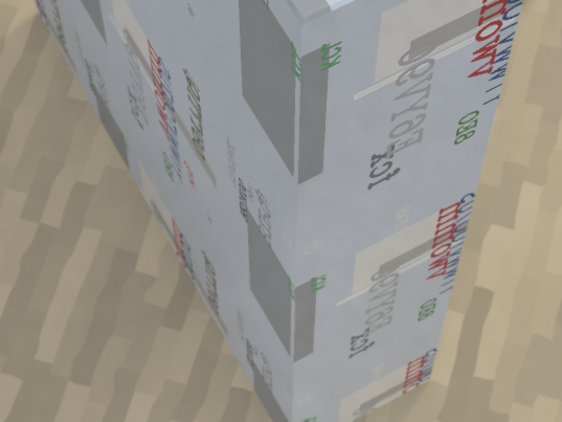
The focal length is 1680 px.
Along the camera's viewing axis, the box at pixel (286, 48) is 0.34 m out.
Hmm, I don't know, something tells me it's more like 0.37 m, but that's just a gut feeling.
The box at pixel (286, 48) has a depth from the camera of 0.34 m.
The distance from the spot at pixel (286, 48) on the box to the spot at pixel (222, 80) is 0.07 m.
